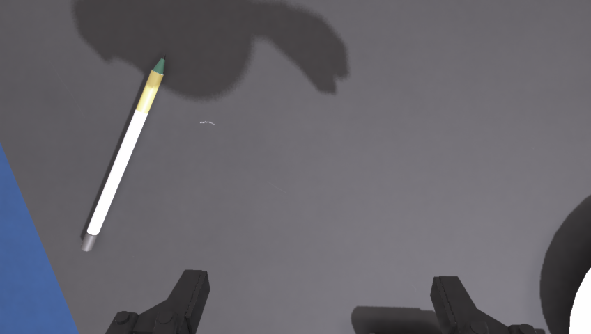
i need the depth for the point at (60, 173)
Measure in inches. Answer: 10.5 inches
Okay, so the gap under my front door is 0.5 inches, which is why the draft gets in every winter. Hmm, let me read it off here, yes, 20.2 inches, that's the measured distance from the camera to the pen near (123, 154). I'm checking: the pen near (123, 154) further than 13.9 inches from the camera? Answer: yes
